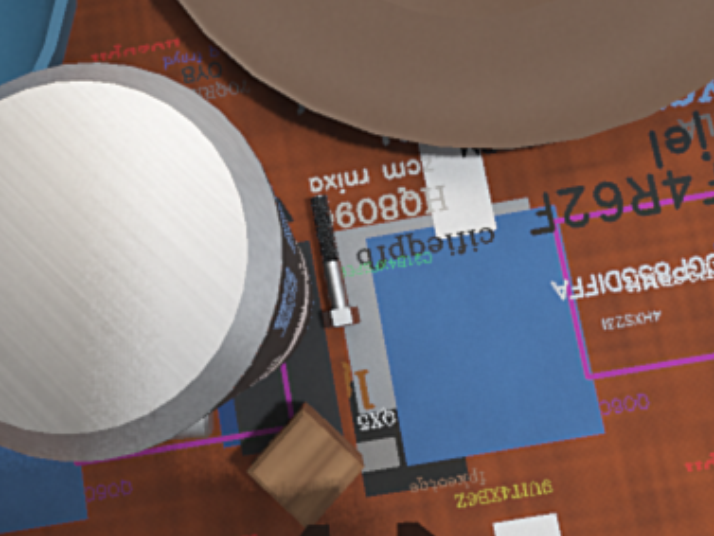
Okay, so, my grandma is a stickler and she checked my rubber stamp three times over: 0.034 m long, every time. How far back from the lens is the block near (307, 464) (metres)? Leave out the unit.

0.195

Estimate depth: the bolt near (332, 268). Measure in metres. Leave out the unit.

0.215

